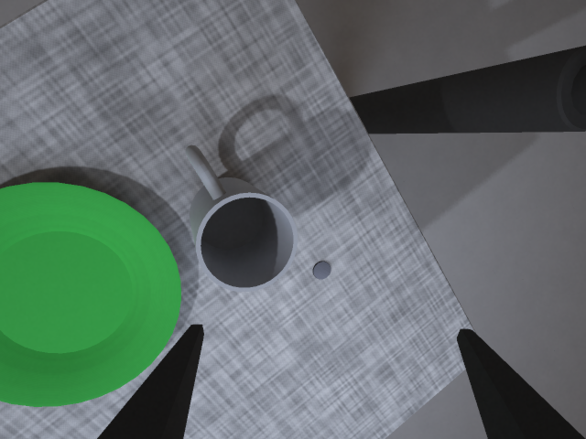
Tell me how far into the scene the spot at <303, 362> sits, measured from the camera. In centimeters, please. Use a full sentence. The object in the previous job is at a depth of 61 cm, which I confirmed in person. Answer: Measured from the camera, the spot at <303, 362> is 39 cm away.
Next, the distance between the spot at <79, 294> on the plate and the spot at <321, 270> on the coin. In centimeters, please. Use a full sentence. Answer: In the real scene, the spot at <79, 294> on the plate and the spot at <321, 270> on the coin are separated by 21 cm, point to point.
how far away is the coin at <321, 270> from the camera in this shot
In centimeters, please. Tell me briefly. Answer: The camera depth at the coin at <321, 270> is 38 cm.
